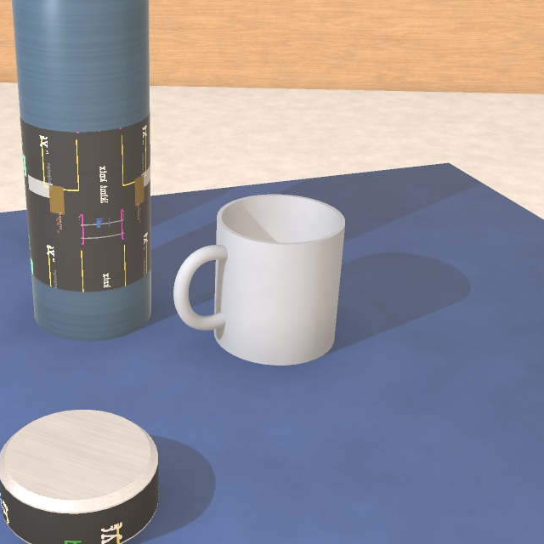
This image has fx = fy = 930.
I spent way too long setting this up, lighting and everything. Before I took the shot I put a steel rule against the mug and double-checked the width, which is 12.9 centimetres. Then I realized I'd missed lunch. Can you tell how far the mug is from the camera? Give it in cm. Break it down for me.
Actual size = 12.9 cm (from the question)
Edge pixels: (178, 270), (338, 285)
Apparent size = sqrt((338 - 178)^2 + (285 - 270)^2) = 161 px
Depth = focal length * actual size / apparent size = 930 * 12.9 / 161 = 74.5 cm
